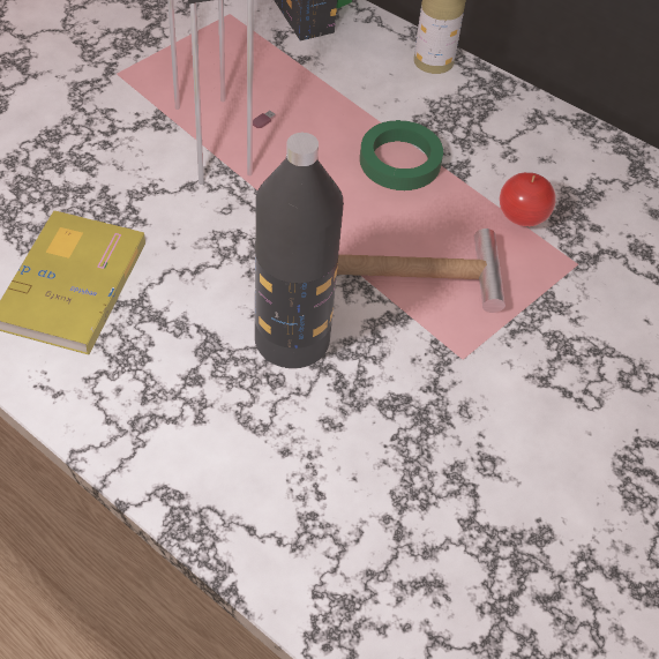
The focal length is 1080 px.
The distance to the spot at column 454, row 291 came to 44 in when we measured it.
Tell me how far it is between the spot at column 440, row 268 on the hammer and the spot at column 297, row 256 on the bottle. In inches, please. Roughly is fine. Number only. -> 9
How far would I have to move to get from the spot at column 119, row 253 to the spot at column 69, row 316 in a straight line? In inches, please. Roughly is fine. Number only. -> 4
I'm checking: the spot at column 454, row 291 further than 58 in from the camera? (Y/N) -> N
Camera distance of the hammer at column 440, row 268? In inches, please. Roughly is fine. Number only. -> 44
